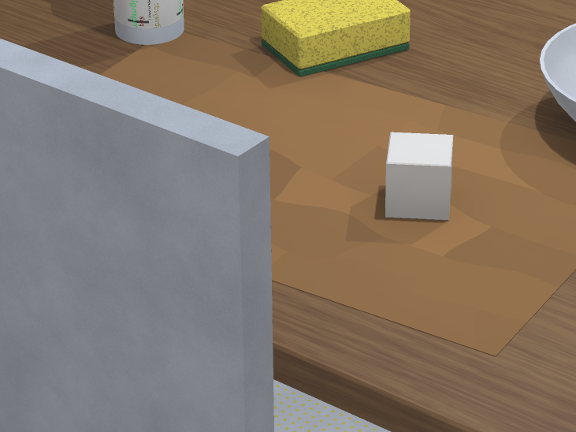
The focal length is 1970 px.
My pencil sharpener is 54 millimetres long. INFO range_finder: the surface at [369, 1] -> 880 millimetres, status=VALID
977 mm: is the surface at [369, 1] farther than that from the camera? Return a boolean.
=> False
